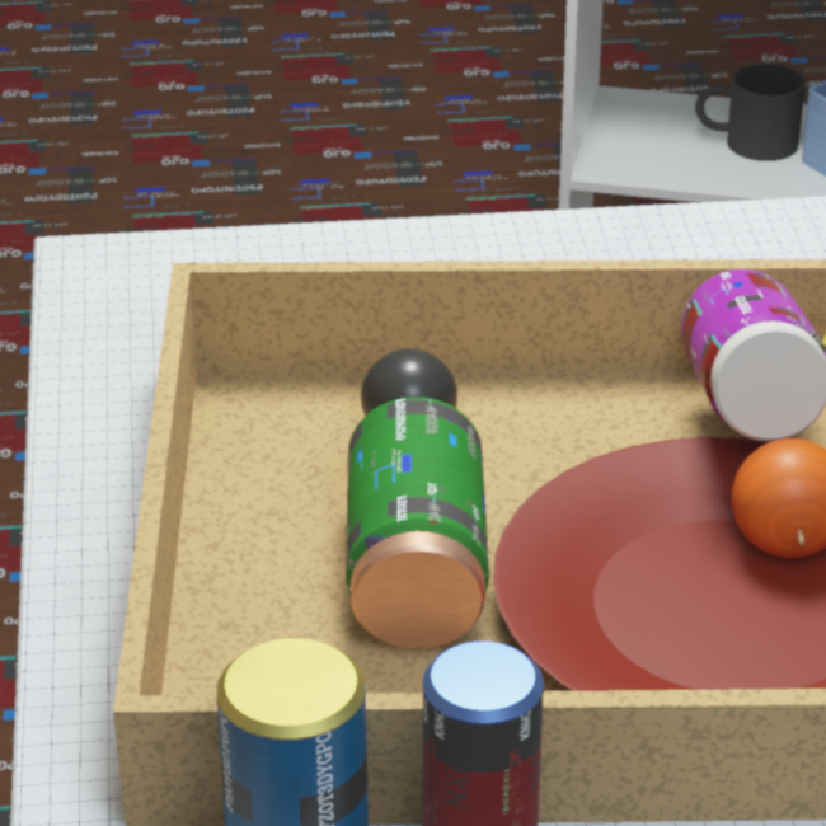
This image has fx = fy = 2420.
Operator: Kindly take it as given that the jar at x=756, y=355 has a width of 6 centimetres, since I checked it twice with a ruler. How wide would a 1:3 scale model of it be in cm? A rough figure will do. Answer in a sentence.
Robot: Going by the figure you gave, it's 2 centimetres.
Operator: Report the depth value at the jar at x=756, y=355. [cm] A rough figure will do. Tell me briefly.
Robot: 115 centimetres from the camera.
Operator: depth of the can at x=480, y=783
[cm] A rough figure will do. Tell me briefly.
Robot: 93 centimetres from the camera.
